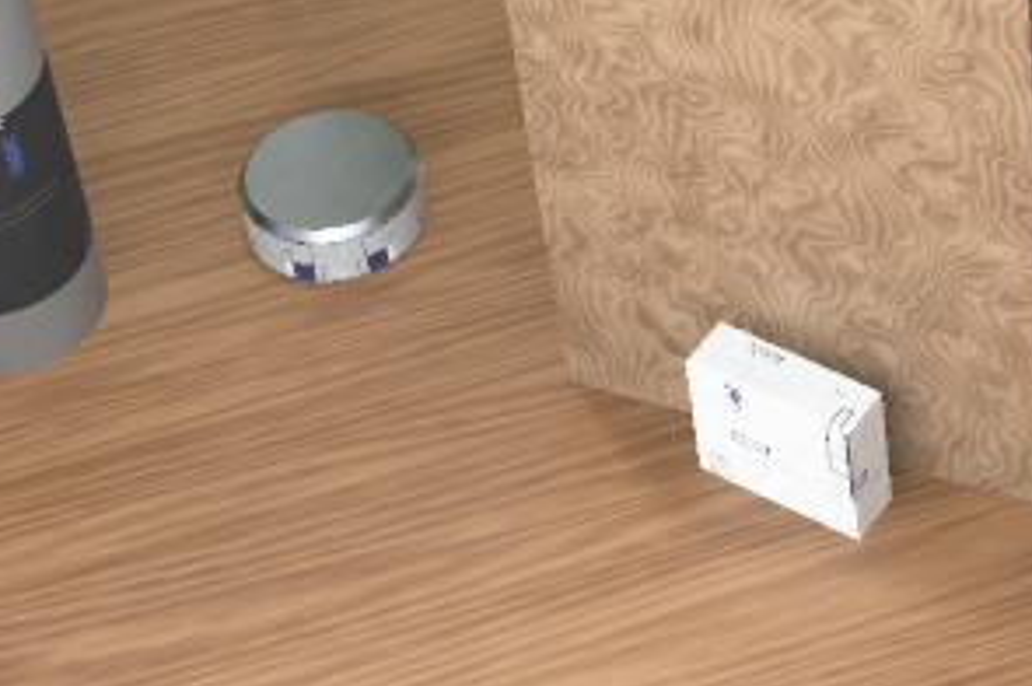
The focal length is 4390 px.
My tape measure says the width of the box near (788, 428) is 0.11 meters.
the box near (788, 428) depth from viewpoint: 2.2 meters
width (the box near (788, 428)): 0.11 meters
